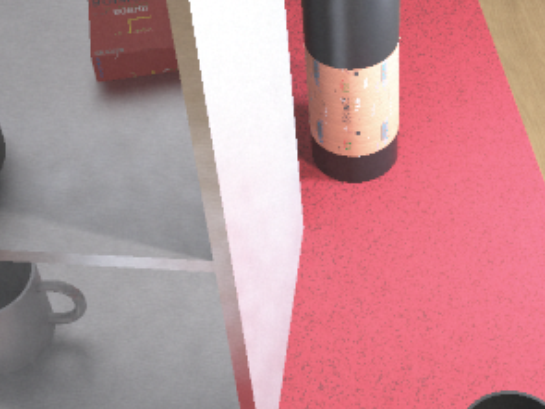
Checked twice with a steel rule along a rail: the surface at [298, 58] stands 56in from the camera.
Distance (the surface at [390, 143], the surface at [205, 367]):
12.5in
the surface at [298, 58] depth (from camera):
56in
